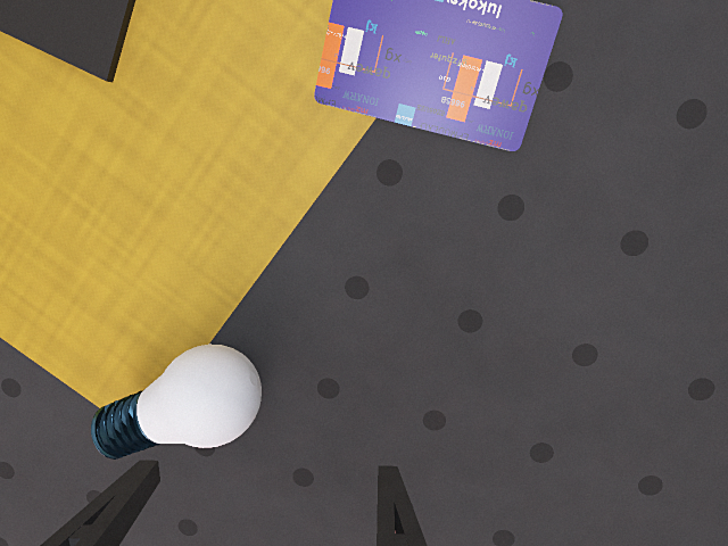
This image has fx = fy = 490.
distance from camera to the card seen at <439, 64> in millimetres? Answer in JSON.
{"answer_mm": 193}

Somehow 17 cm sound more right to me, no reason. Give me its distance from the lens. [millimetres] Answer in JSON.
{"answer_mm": 193}

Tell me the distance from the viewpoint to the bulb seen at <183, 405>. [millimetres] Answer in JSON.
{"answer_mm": 197}

